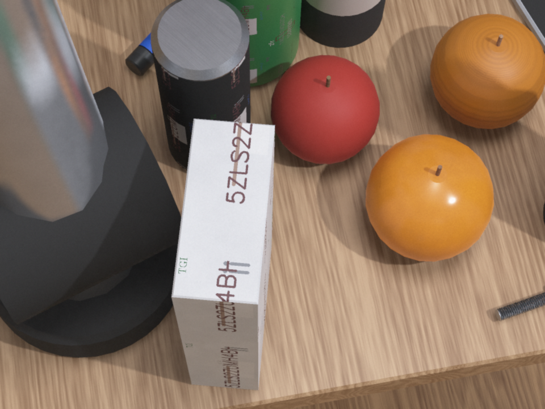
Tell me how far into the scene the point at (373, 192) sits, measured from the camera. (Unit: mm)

676

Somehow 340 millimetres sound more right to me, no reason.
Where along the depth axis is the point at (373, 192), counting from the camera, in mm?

676

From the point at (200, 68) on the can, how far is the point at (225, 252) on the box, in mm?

122

